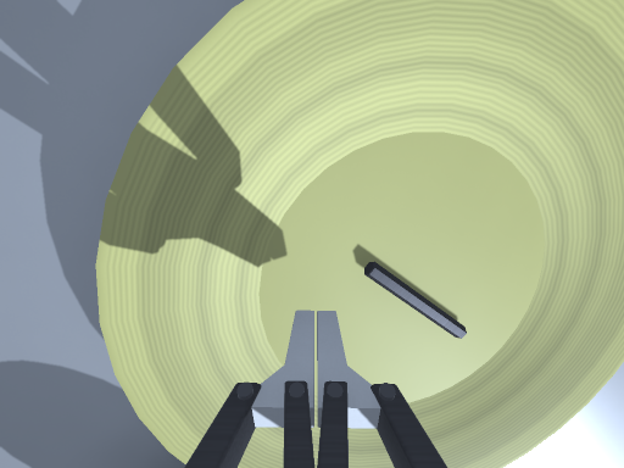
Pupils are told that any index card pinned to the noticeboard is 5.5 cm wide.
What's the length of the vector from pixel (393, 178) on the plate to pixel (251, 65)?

7.1 cm

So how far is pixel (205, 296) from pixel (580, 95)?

17.7 cm

